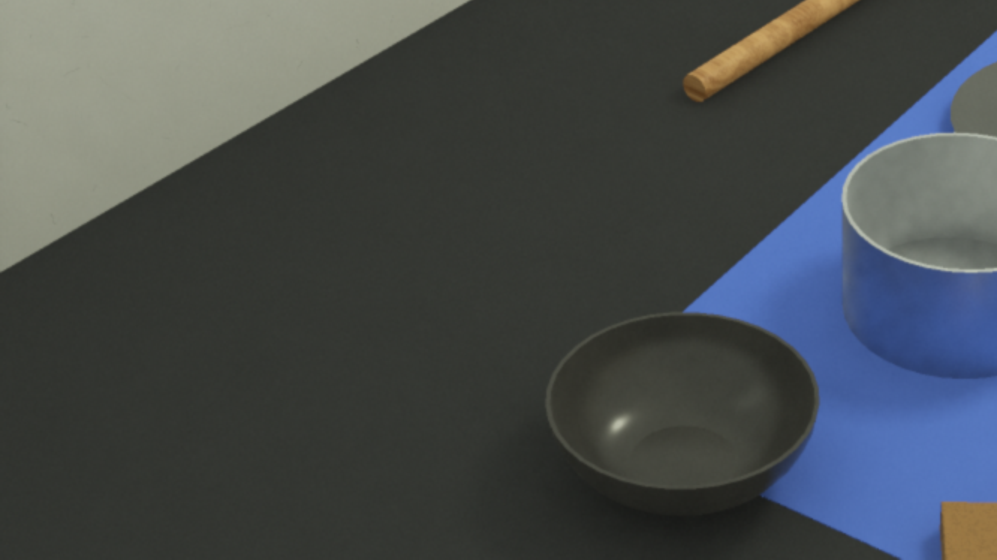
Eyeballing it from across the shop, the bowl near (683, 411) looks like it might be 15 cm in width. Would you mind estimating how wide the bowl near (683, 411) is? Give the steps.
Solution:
Depth ≈ 164.6 cm
Edge pixels: (551, 430), (817, 397)
Size in the image = √((817 - 551)² + (430 - 397)²) = 268 px
Focal length ≈ 2490 px
True size = depth · size in the image / focal length = 164.6 · 268 / 2490 = 17.7 cm
